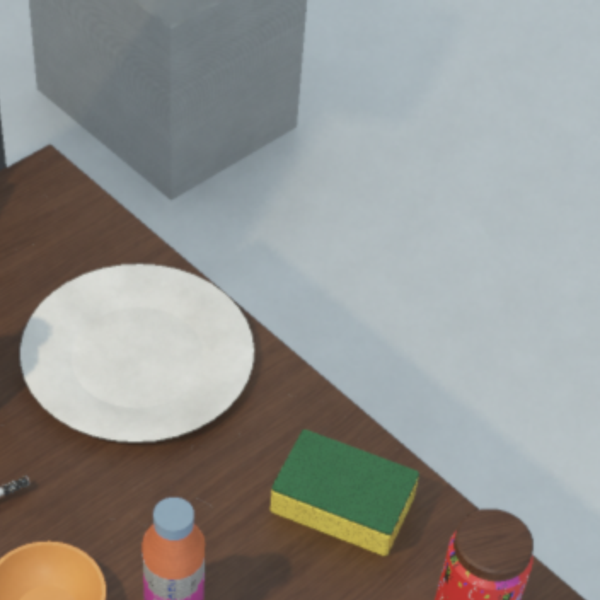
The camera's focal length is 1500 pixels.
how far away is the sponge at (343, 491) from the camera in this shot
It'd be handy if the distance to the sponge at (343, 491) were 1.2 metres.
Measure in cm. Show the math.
True size ≈ 11.1 cm
Endpoints: (281, 467), (405, 515)
Apparent size = sqrt((405 - 281)^2 + (515 - 467)^2) = 133 px
Distance = focal length * true size / apparent size = 1500 * 11.1 / 133 = 125.2 cm
